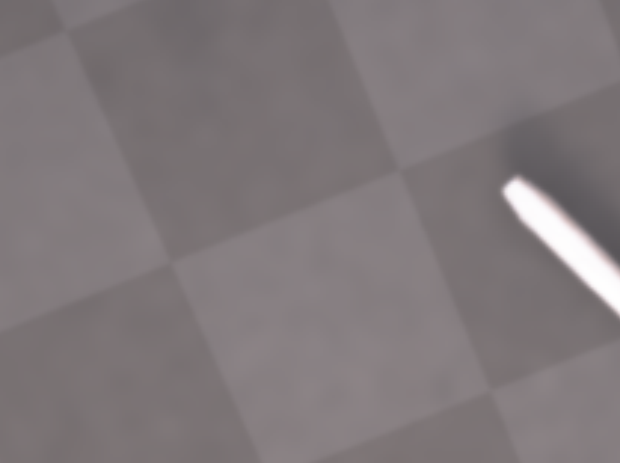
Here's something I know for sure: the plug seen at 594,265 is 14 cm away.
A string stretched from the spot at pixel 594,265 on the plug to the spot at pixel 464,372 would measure 2.9 cm.
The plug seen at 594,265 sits 14 cm from the camera.
